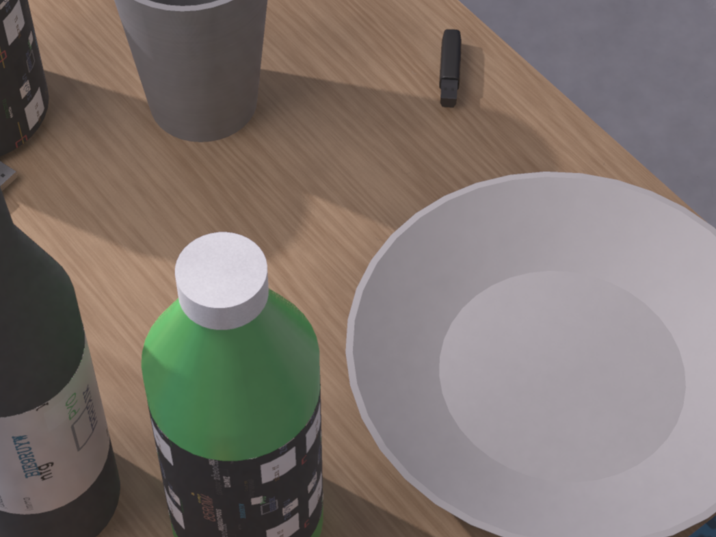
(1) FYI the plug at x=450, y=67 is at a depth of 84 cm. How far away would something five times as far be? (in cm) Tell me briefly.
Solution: That would be 420 cm.
